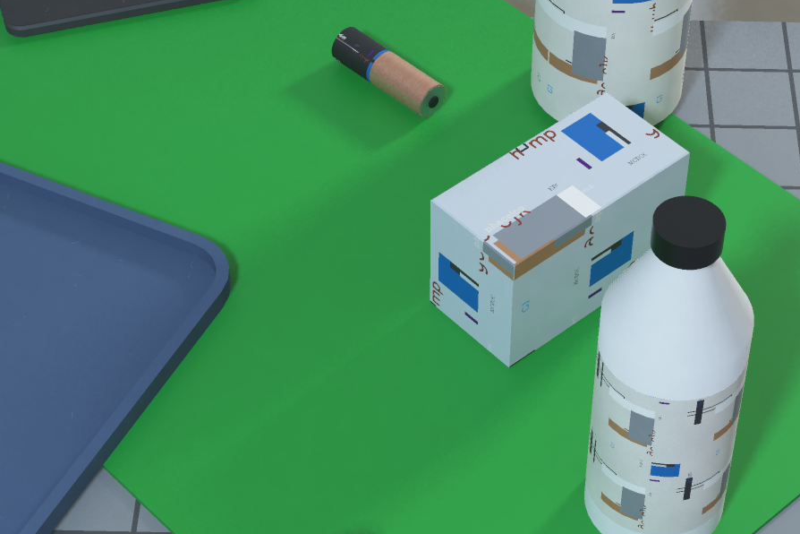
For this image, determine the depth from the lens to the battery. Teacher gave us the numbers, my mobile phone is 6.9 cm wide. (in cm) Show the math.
True span ≈ 2.0 cm
Opposite edges: (378, 87), (398, 56)
Apparent span = √((398 - 378)² + (87 - 56)²) = 37 px
Focal length ≈ 2150 px
Depth = focal length × true span / apparent span = 2150 × 2.0 / 37 = 116.2 cm
